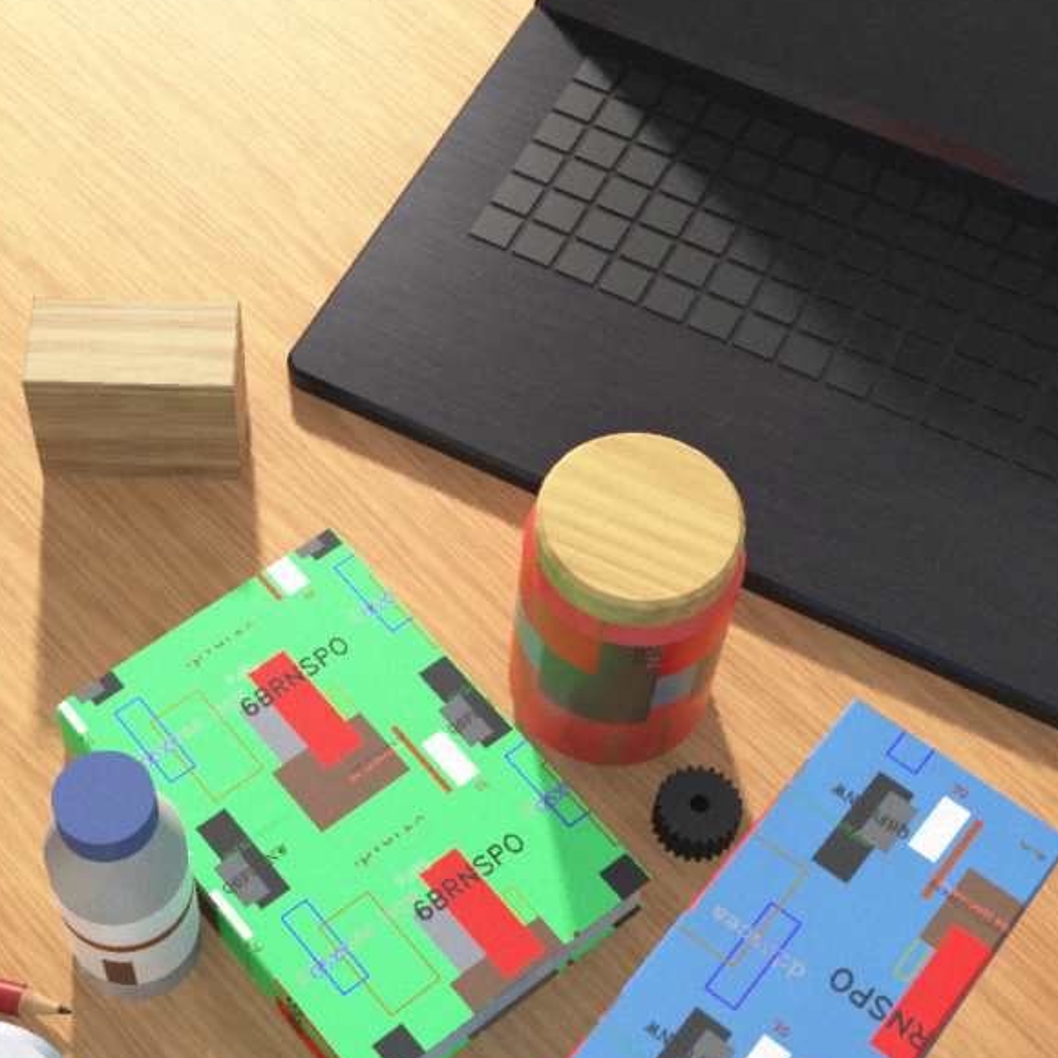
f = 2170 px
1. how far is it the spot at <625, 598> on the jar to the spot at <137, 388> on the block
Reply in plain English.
Straight-line distance, the spot at <625, 598> on the jar to the spot at <137, 388> on the block: 8 inches.
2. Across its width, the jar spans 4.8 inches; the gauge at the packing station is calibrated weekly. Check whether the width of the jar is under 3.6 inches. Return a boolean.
False
